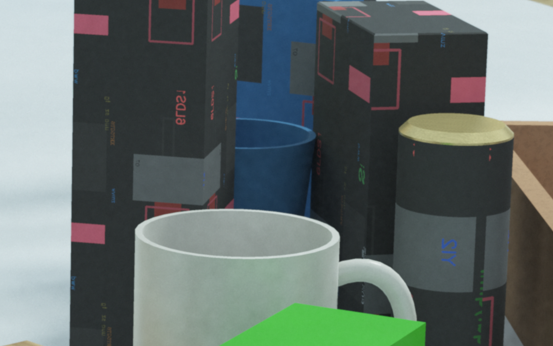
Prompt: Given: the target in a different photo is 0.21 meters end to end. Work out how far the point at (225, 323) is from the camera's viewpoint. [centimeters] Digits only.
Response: 110.2

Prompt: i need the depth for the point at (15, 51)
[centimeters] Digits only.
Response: 211.4

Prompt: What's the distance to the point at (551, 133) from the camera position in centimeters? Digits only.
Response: 151.1

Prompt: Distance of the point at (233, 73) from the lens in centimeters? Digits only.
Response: 126.6

